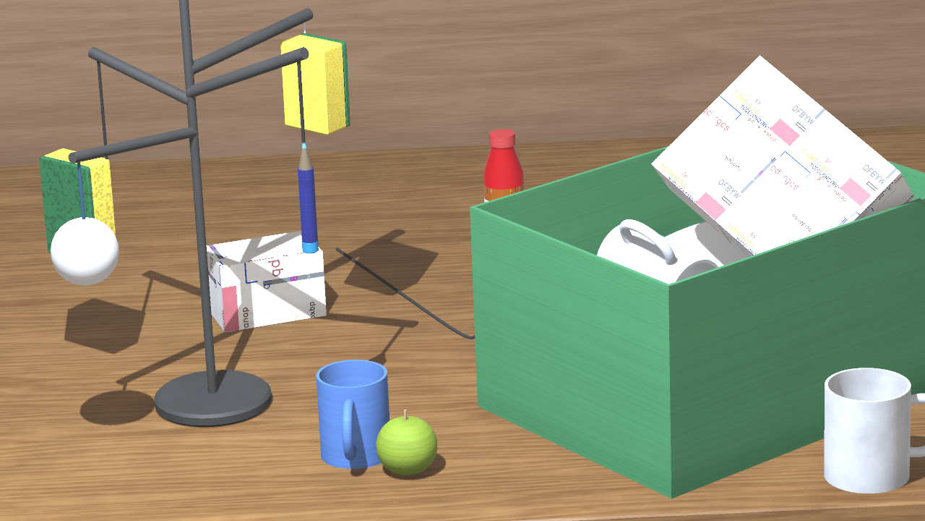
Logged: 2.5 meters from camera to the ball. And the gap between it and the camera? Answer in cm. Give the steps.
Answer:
Depth = 250.0 cm (your figure)
No estimate is needed, so the answer is 250.0 cm.
